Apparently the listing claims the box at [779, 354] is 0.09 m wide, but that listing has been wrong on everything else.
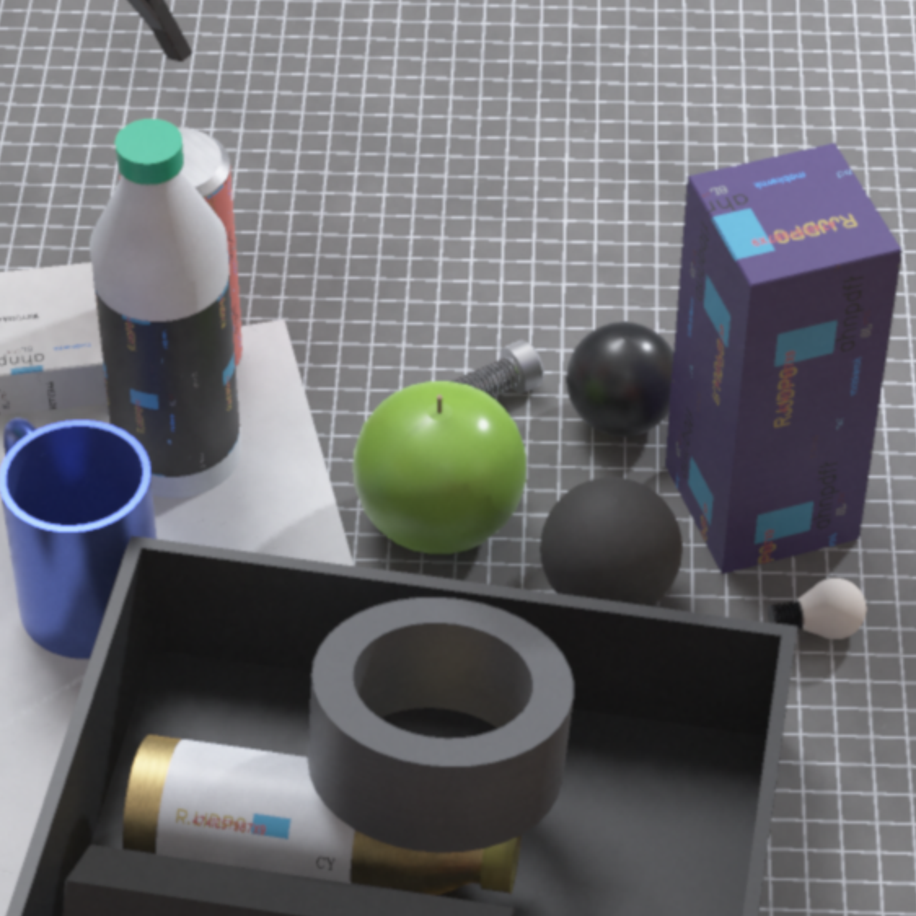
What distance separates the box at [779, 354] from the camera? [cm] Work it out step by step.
Physical size ≈ 10.3 cm
Opposite edges: (673, 350), (885, 366)
Size in pixels = √((885 − 673)² + (366 − 350)²) = 213 px
Focal length ≈ 3120 px
Depth = focal length × physical size ÷ size in pixels = 3120 × 10.3 ÷ 213 = 150.9 cm
